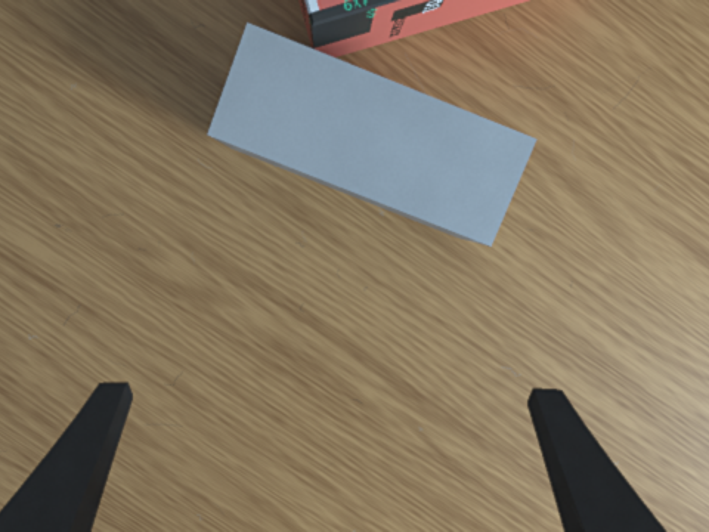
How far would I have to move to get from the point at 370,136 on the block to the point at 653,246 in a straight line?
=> 12.9 centimeters
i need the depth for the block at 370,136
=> 16.8 centimeters
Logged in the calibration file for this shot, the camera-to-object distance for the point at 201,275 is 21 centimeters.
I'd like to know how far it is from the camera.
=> 21 centimeters
